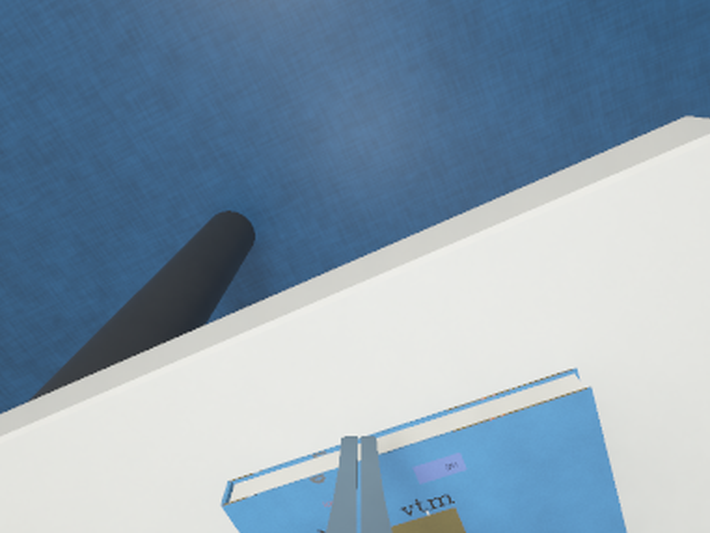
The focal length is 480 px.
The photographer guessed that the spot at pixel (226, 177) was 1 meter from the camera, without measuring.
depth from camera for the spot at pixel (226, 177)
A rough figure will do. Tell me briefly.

It's roughly 0.88 meters from the lens.

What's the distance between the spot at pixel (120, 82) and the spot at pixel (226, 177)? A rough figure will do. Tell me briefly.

Around 0.22 meters, point to point.

